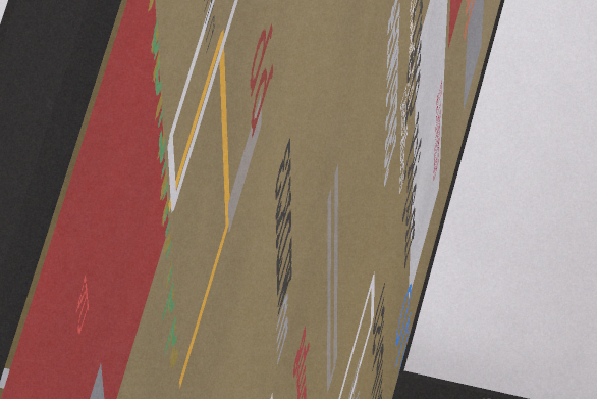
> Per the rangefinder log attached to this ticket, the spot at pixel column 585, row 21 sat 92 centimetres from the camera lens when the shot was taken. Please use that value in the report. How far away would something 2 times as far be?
184 centimetres.
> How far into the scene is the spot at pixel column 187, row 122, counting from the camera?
46 centimetres.
